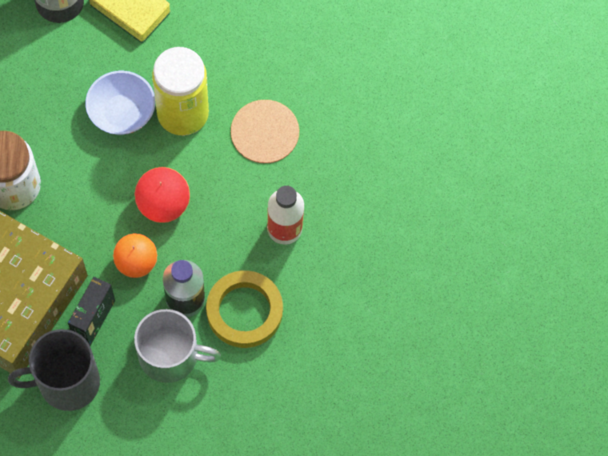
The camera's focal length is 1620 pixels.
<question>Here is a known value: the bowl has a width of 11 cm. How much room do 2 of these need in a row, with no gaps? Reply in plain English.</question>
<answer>That comes to 22 cm.</answer>
